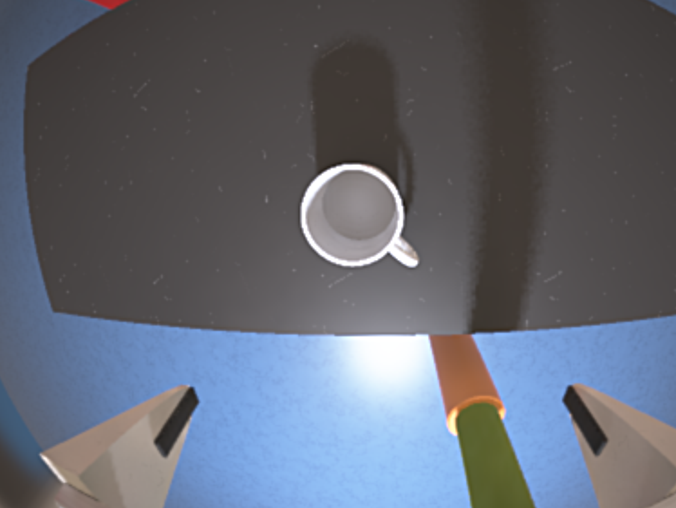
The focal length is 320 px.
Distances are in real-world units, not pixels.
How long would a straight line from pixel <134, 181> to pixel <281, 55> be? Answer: The 3D distance between pixel <134, 181> and pixel <281, 55> comes to 26.1 cm.
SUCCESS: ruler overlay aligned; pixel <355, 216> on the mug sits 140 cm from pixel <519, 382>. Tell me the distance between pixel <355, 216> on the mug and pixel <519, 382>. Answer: Straight-line distance, pixel <355, 216> on the mug to pixel <519, 382>: 140 cm.
